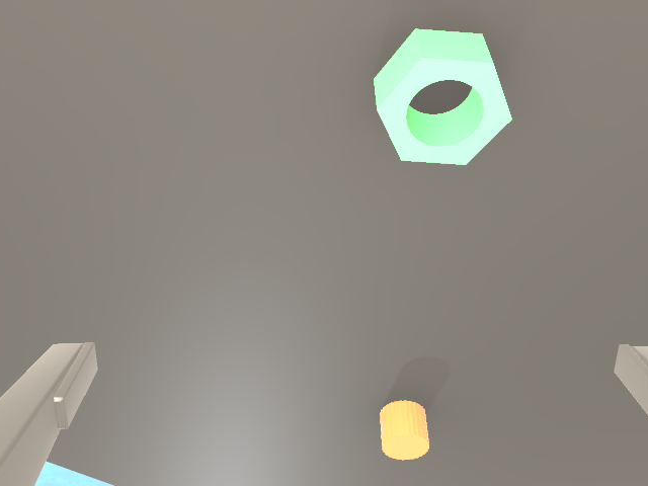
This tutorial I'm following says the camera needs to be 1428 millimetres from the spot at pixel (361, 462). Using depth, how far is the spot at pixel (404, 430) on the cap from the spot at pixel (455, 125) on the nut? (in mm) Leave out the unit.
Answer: 147
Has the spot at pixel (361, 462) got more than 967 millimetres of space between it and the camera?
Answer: Nope.
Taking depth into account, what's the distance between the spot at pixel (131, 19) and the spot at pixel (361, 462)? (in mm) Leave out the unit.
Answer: 238
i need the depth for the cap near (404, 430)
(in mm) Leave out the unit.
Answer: 294
